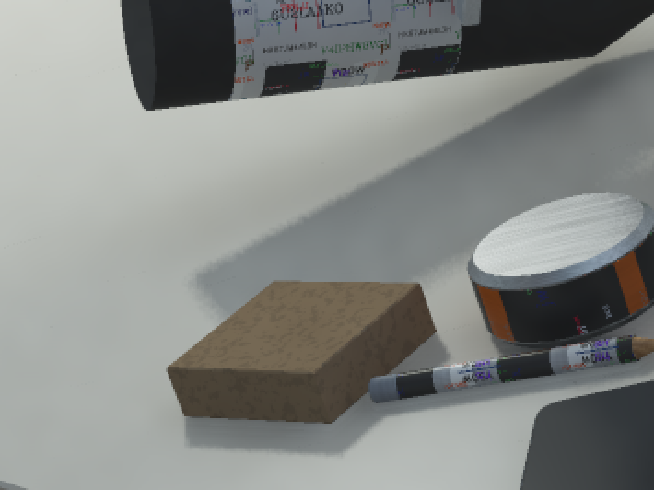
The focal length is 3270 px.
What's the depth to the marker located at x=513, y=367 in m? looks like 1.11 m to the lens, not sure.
1.37 m.

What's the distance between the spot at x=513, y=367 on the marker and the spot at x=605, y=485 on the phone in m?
0.13 m.

